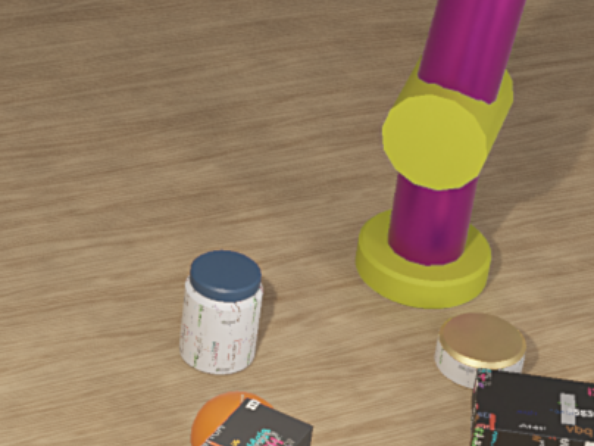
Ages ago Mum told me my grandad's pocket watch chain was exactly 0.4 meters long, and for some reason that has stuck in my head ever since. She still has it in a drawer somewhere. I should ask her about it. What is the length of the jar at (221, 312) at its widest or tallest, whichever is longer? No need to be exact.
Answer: ~0.1 meters.
